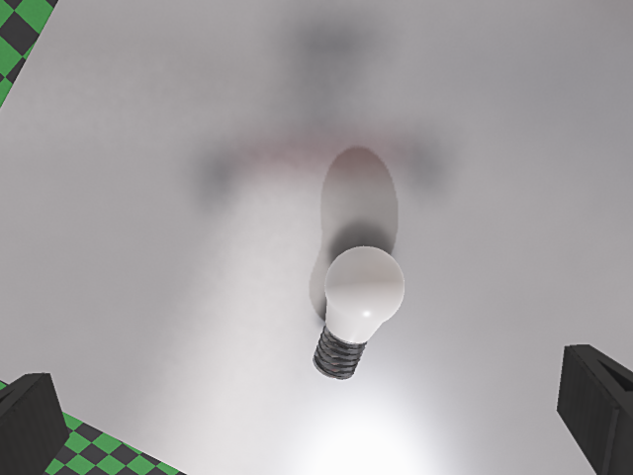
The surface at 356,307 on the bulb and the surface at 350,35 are 8.6 centimeters apart.
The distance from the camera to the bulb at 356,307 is 15.2 centimeters.
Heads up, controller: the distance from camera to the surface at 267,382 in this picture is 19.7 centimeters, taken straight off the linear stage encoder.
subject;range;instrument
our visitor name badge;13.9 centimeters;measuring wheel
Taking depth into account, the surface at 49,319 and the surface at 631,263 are 22.3 centimeters apart.
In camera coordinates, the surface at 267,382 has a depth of 19.7 centimeters.
